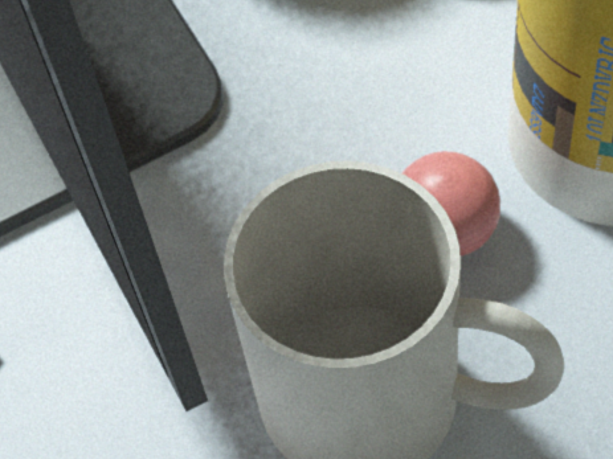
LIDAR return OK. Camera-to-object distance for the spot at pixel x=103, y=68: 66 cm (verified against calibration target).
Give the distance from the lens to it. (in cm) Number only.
66
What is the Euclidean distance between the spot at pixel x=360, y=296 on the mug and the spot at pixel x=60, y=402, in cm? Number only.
12.9
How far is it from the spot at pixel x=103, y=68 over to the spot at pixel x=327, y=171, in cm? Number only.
19
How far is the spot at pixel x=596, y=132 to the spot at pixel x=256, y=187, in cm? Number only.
15
